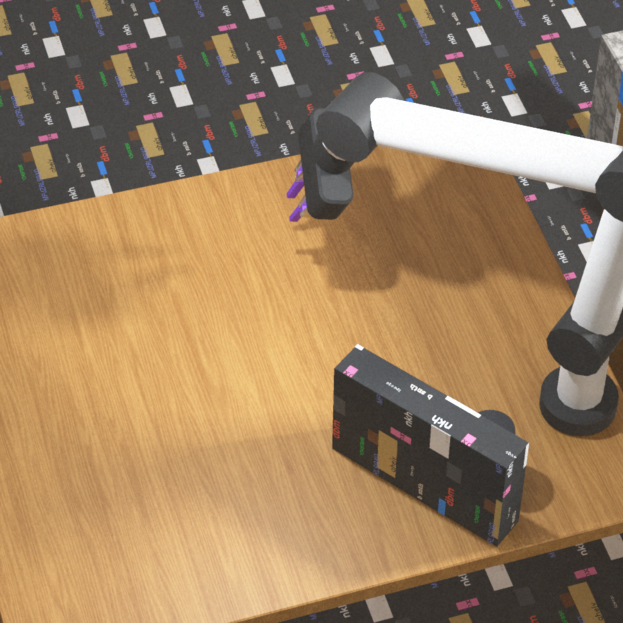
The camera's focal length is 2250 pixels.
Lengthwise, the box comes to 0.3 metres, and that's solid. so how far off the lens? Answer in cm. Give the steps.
Real span = 30.0 cm, as given
Edge pixels: (333, 387), (520, 499)
Apparent span = √((520 − 333)² + (499 − 387)²) = 218 px
Distance = focal length × real span ÷ apparent span = 2250 × 30.0 ÷ 218 = 309.6 cm
